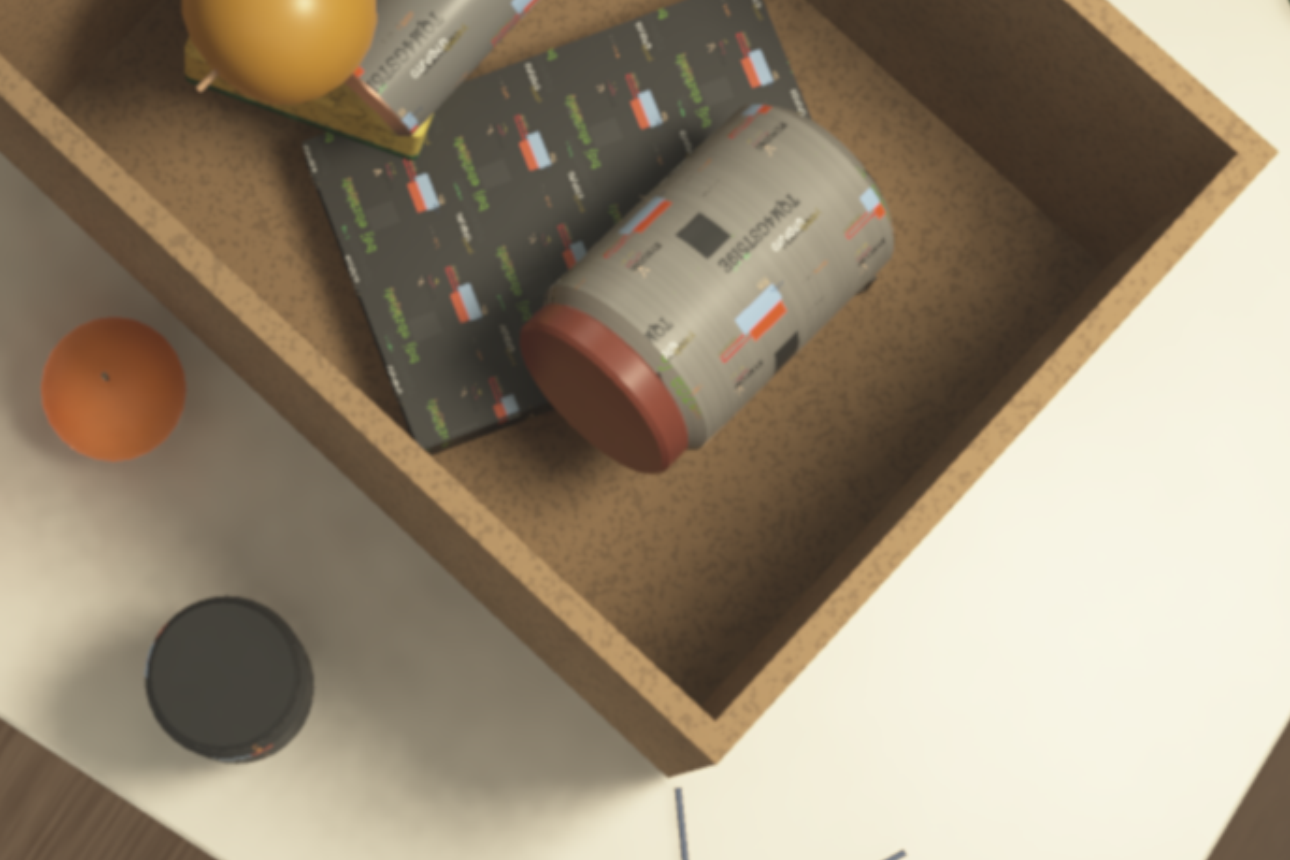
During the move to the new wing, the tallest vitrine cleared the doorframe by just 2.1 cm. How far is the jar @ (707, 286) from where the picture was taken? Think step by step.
True span ≈ 8.4 cm
Edge pixels: (633, 211), (785, 363)
Span in the image = √((785 - 633)² + (363 - 211)²) = 215 px
Focal length ≈ 3000 px
Depth = focal length · true span / span in the image = 3000 · 8.4 / 215 = 117.2 cm
